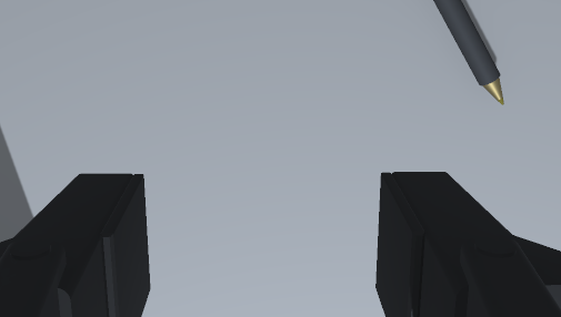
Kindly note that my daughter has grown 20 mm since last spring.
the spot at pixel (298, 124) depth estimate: 233 mm
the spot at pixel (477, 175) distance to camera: 244 mm
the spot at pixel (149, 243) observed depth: 241 mm
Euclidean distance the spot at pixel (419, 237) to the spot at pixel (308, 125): 145 mm
